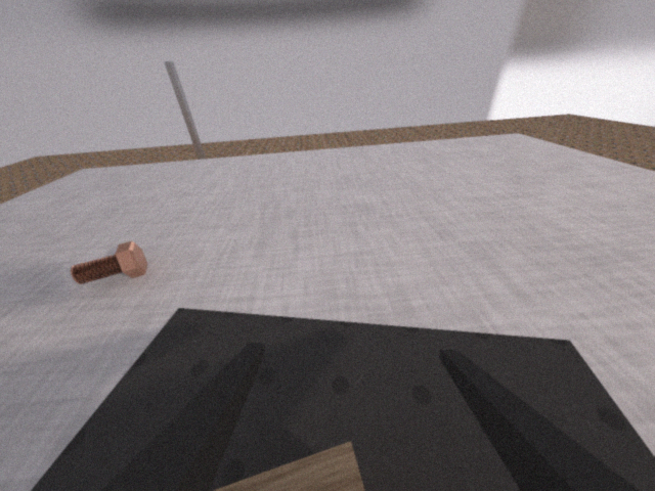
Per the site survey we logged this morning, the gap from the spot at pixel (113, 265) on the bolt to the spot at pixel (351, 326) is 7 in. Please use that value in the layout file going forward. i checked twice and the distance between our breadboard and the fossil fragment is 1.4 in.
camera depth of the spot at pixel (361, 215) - 10 in
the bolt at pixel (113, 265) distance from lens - 7 in
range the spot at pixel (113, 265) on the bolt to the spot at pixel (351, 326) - 7 in
